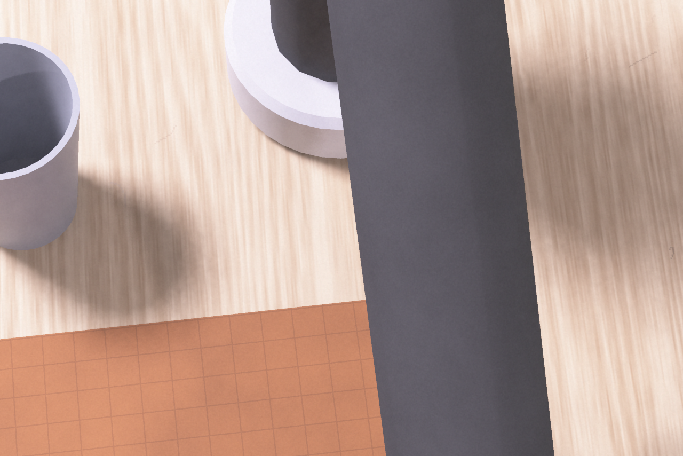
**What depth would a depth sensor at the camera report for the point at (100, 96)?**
about 1055 mm

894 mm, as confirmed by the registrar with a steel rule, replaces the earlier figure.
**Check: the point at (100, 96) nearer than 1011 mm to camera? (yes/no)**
yes

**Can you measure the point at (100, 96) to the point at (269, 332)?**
about 124 mm

